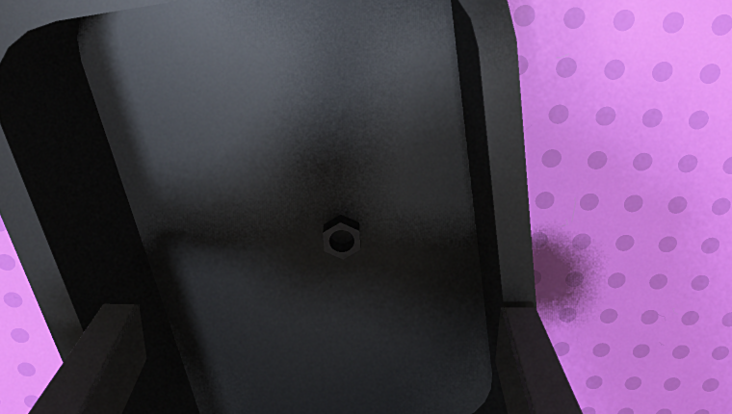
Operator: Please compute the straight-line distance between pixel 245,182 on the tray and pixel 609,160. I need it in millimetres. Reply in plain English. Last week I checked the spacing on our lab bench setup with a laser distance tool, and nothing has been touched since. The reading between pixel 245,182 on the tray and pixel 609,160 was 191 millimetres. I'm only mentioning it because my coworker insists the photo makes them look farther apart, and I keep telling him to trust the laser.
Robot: I get 191 millimetres.
